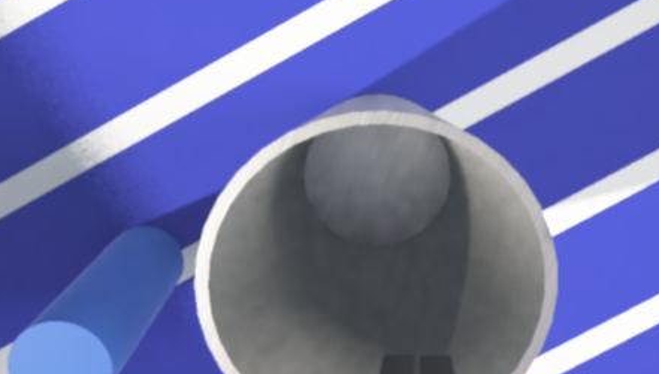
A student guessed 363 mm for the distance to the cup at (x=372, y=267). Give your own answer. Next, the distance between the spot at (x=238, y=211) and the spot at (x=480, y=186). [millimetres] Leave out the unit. 79
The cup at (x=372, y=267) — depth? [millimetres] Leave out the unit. 273
